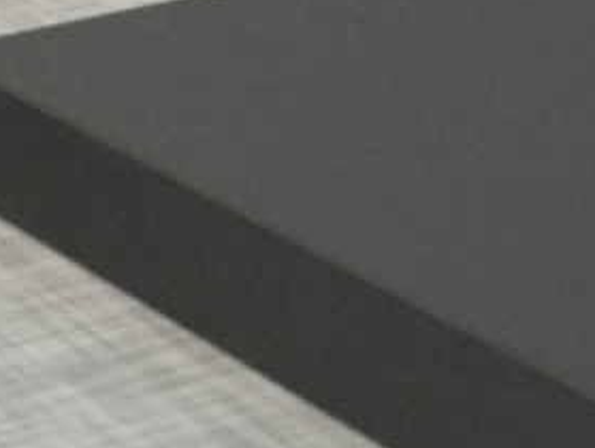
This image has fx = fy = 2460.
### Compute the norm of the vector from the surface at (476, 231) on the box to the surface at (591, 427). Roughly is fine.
Just about 5cm.

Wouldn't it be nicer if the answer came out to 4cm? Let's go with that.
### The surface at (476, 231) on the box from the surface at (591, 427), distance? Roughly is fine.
roughly 5cm

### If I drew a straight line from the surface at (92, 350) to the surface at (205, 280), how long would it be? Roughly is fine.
It's about 2cm.

